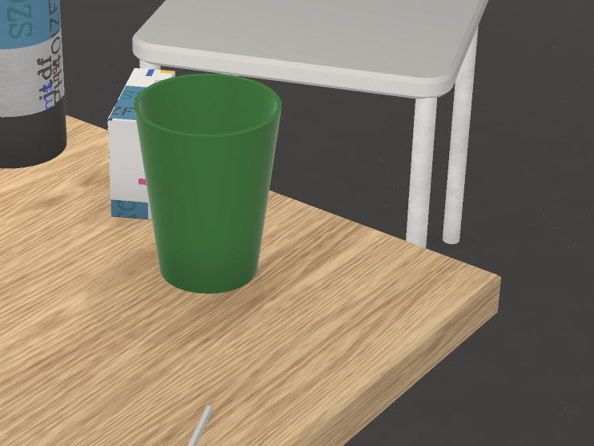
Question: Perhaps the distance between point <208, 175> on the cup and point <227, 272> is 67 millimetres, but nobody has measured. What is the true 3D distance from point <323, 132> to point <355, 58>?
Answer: Approximately 844 millimetres

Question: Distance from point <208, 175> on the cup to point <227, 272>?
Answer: Approximately 74 millimetres

